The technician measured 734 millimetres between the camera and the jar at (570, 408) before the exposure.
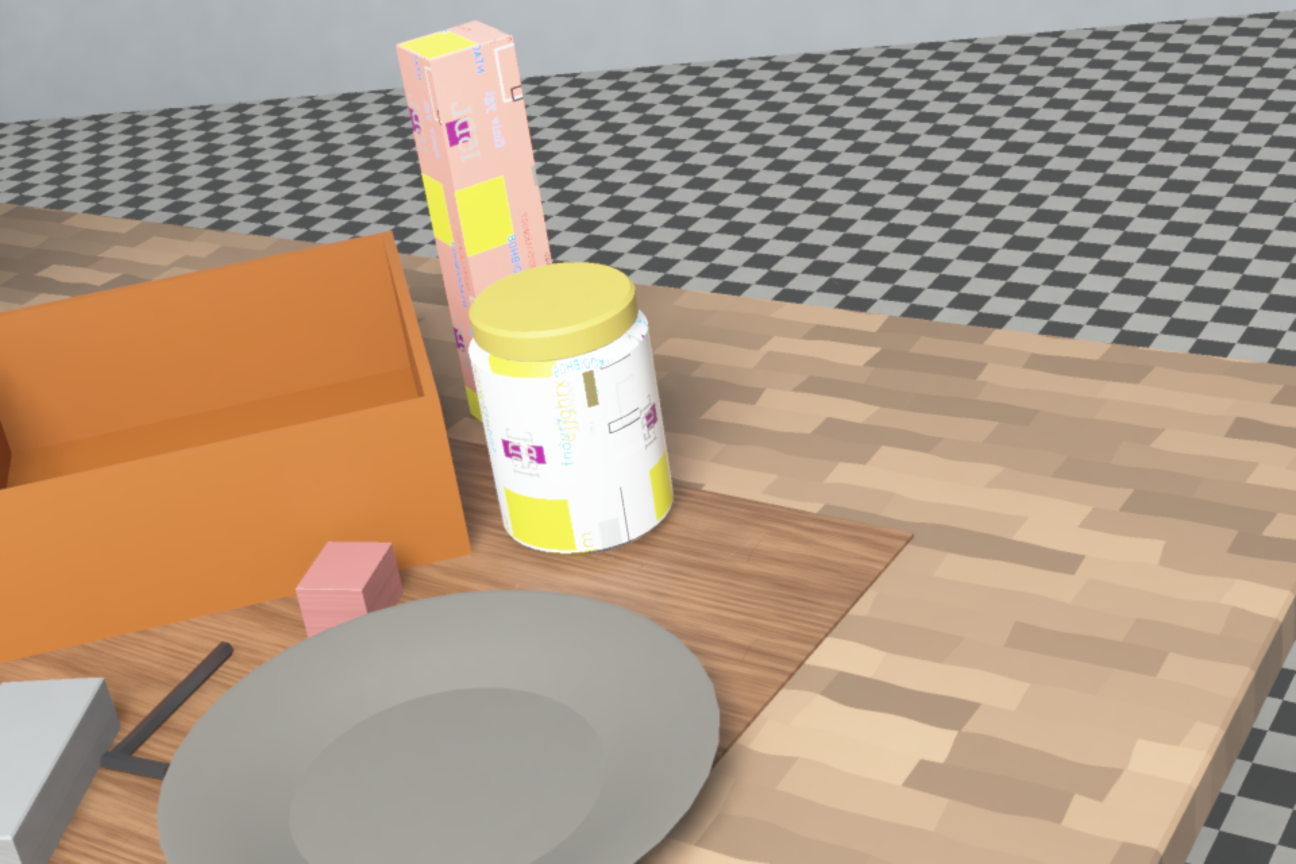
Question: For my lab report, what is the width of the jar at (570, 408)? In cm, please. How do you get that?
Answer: Depth ≈ 73.4 cm (as stated)
Endpoints: (484, 424), (658, 395)
Size in the image = sqrt((658 - 484)^2 + (424 - 395)^2) = 176 px
Focal length ≈ 1960 px
Actual size = depth * size in the image / focal length = 73.4 * 176 / 1960 = 6.6 cm
